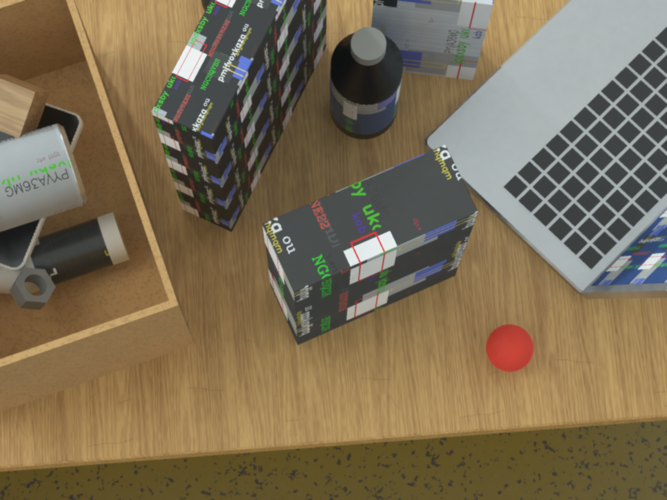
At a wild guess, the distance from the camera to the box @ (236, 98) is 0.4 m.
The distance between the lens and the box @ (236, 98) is 1.22 m.
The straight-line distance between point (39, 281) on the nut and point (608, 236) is 0.52 m.
